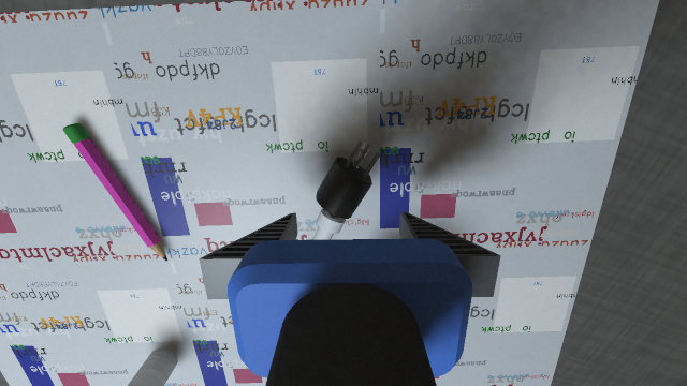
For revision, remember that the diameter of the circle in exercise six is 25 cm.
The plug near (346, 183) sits 16.6 cm from the camera.
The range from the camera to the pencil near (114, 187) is 19.7 cm.
